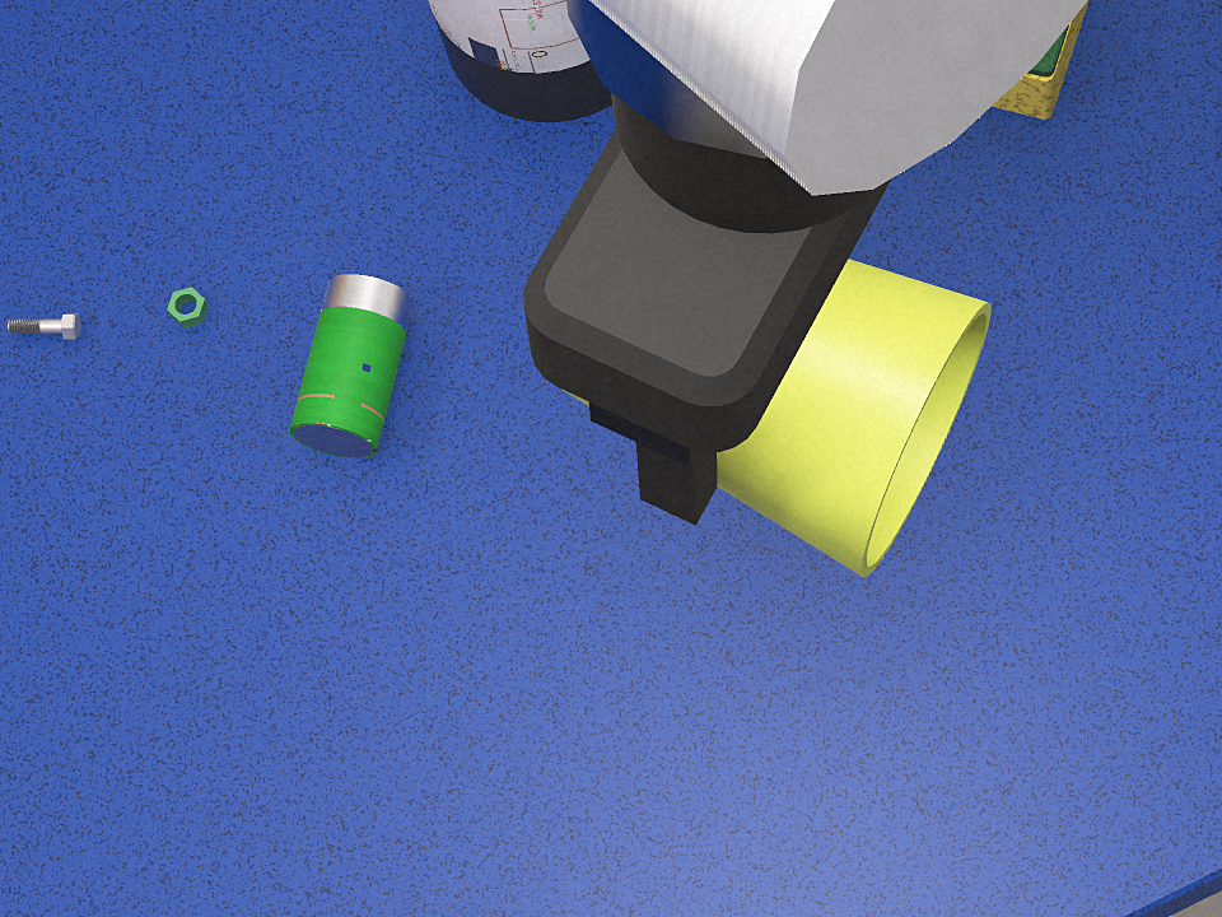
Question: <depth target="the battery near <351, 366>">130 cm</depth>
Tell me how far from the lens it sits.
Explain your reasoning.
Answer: Depth = 130.0 cm (from the question)
No estimate is needed, so the answer is 130.0 cm.
